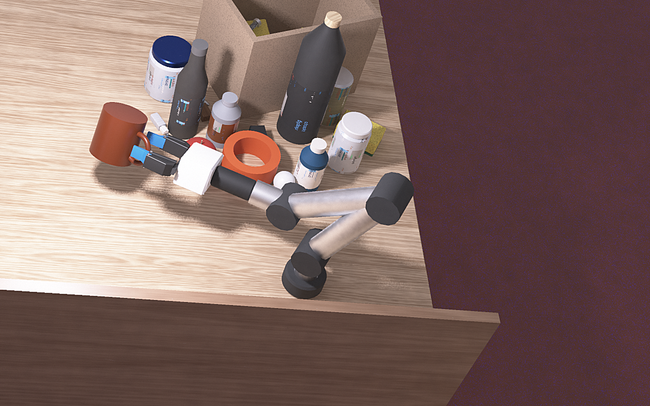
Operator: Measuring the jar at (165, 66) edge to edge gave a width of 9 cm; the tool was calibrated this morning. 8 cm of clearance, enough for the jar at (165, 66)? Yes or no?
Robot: no
